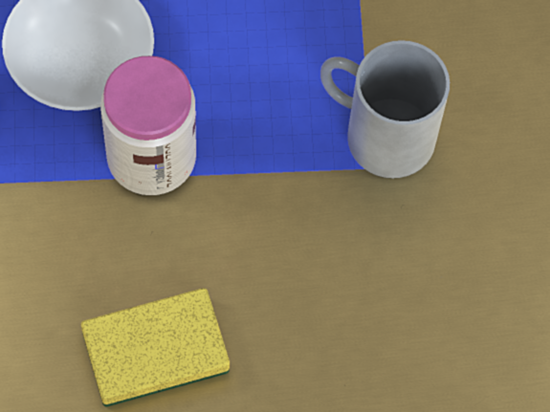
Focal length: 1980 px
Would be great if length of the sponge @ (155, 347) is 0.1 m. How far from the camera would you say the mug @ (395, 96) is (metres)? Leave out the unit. 1.79
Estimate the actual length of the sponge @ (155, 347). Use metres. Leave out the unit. 0.11
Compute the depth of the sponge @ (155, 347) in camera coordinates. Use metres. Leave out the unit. 1.7
